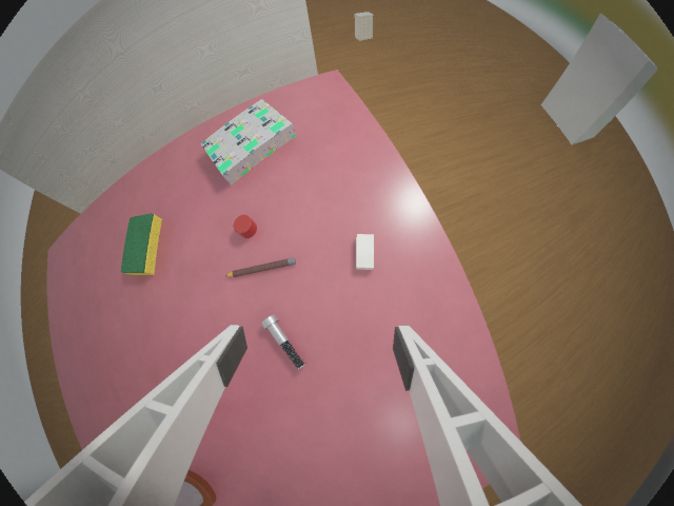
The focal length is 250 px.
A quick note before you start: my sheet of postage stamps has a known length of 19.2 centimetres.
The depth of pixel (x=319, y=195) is 36.7 centimetres.
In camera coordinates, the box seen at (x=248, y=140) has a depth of 36.5 centimetres.
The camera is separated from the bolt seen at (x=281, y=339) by 30 centimetres.
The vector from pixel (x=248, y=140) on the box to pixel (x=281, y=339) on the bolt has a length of 31.3 centimetres.
